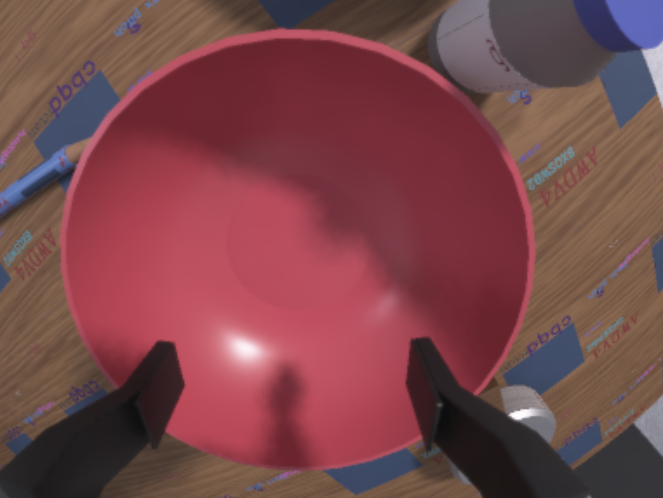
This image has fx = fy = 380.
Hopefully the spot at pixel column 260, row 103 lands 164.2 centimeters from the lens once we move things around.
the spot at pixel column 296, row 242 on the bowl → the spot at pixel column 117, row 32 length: 15.3 centimeters
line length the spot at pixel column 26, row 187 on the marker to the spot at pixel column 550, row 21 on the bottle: 25.8 centimeters
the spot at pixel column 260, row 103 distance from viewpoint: 15 centimeters
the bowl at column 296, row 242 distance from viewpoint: 19.7 centimeters
